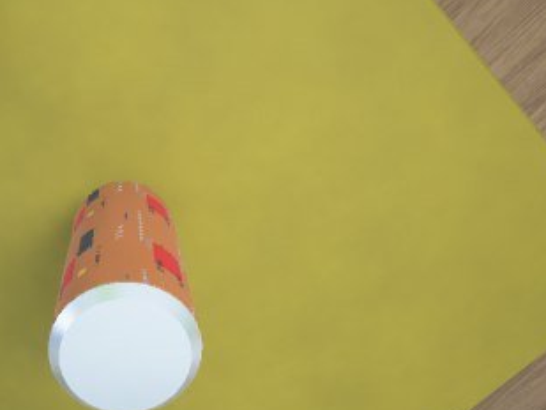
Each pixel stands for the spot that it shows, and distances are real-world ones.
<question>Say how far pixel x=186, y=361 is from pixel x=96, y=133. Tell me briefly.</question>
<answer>Straight line: 14.8cm.</answer>
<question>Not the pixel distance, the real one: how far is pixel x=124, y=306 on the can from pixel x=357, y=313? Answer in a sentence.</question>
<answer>My estimate is 20.6cm.</answer>
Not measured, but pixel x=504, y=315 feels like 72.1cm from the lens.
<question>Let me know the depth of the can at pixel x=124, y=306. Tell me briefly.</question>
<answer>18.7cm, roughly.</answer>
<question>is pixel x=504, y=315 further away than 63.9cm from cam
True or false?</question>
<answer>False.</answer>
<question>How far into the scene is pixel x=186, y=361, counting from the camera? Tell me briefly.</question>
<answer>Close to 19.9cm.</answer>
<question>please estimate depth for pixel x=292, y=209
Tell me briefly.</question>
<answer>About 33.7cm.</answer>
